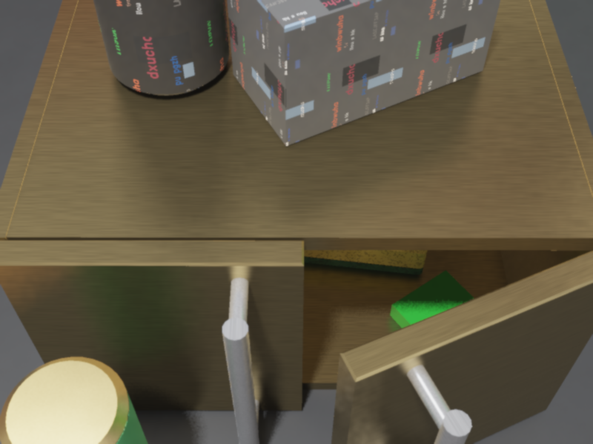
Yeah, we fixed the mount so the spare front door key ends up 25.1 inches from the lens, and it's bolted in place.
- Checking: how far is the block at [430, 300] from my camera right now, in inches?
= 18.6
